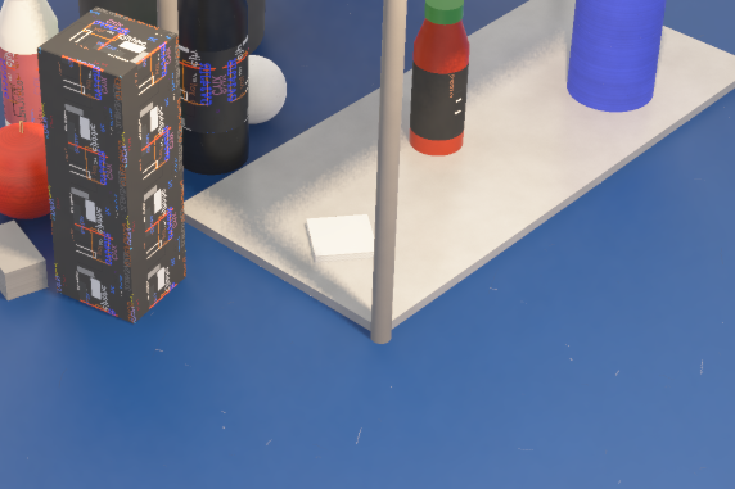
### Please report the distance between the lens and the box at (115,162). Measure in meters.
1.28

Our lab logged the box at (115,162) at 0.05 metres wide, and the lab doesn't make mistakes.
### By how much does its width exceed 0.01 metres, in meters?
0.04

